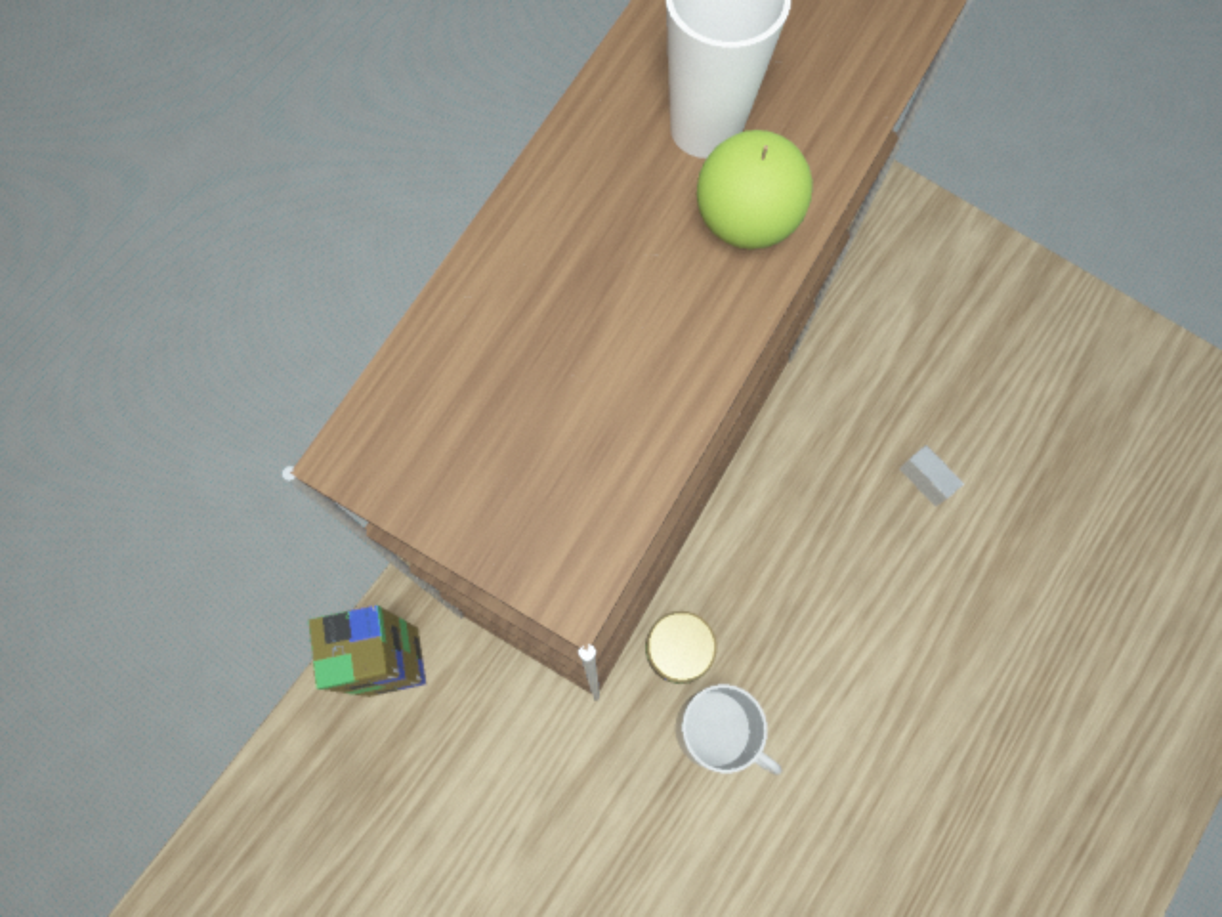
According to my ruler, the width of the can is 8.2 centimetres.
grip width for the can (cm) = 8.2
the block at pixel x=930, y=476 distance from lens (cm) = 112.1
